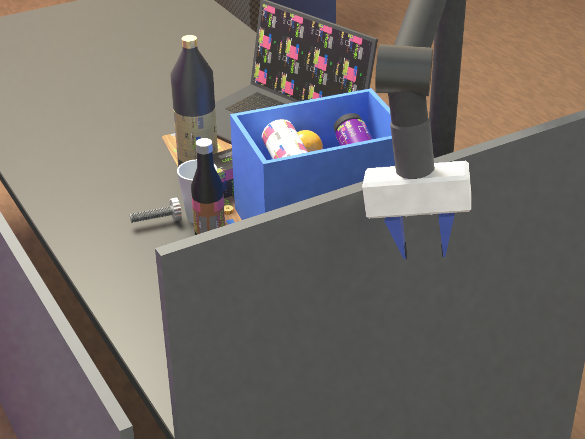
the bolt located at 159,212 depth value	2.1 m
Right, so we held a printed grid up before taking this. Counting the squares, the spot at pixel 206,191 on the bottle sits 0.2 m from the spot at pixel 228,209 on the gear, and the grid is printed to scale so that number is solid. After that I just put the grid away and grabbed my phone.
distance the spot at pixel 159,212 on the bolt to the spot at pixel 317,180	0.4 m
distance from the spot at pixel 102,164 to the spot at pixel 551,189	1.1 m
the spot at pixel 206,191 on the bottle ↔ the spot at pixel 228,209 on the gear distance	0.2 m
